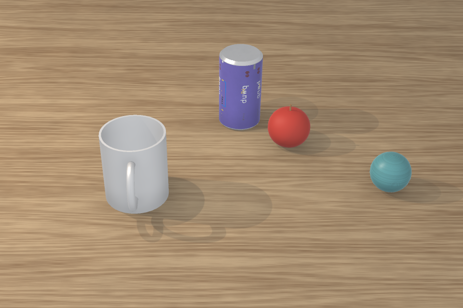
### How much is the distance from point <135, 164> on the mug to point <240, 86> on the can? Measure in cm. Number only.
24.1

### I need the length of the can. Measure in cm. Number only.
13.4

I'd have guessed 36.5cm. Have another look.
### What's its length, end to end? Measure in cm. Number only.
13.4

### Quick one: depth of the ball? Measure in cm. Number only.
91.8

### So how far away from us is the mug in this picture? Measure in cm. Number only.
86.1

